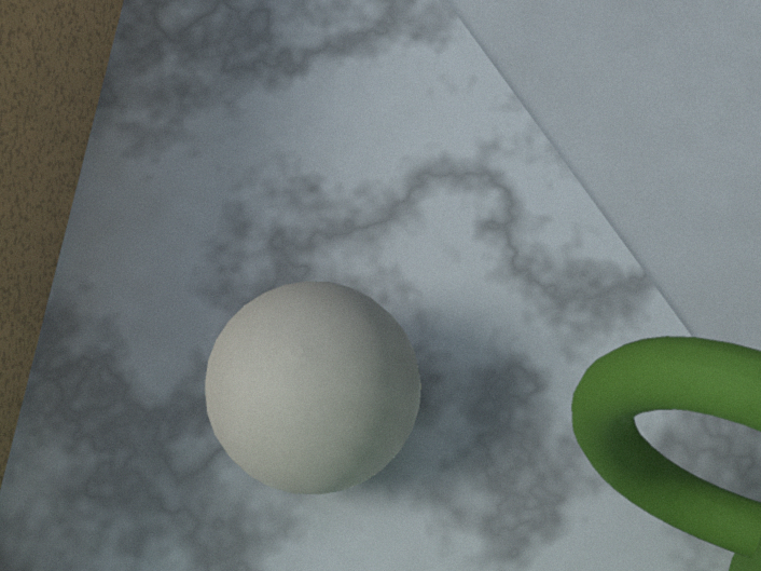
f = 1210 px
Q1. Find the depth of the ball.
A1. Roughly 20.9 centimeters

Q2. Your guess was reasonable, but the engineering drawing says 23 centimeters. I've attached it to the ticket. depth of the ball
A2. 23 centimeters

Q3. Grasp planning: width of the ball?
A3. Roughly 4.3 centimeters

